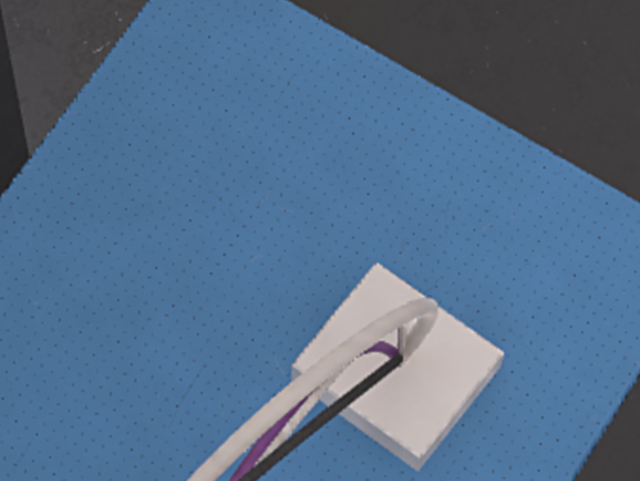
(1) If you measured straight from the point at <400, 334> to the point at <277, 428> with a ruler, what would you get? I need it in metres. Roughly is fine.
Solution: Looks like 0.2 m.
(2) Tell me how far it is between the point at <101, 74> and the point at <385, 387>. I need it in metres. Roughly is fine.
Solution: Looks like 0.4 m.
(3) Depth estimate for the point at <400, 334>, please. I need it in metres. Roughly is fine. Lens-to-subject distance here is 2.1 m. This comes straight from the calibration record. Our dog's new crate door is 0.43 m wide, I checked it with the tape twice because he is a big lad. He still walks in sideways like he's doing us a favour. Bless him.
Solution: The answer is 2.1 m.
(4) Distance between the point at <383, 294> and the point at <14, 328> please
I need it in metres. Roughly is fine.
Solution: 0.3 m
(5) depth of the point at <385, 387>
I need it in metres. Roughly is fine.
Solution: 2.2 m.
